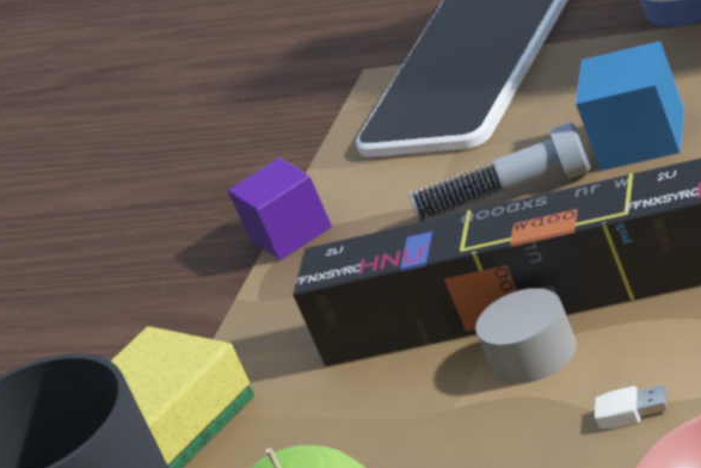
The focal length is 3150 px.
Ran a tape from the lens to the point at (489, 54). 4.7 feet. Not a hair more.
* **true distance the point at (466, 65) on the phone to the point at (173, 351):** 0.8 feet.
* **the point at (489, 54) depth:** 4.7 feet.
